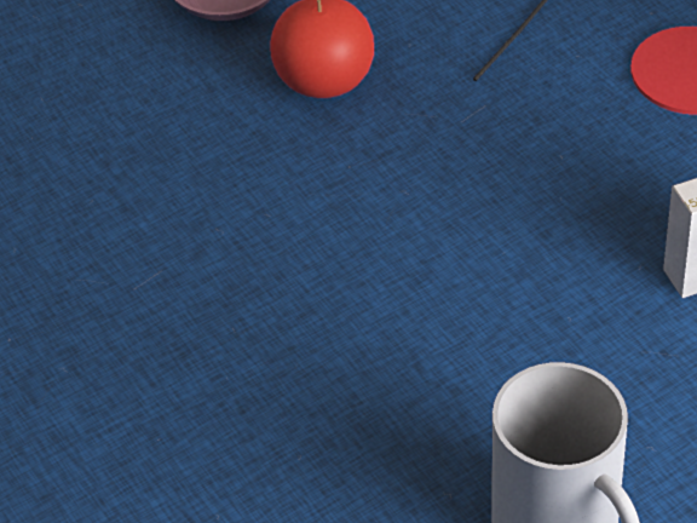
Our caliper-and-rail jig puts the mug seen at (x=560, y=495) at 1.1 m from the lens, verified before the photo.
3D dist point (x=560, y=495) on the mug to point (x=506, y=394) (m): 0.06
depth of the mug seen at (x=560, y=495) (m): 1.1
